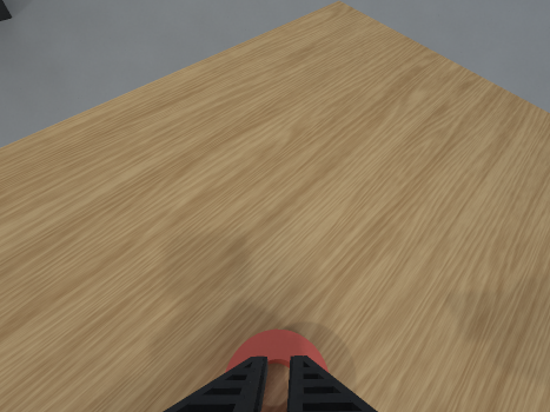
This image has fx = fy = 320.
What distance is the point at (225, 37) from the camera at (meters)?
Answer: ~1.717 m.
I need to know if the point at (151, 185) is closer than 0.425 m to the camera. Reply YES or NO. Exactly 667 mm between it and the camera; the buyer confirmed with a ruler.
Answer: NO.
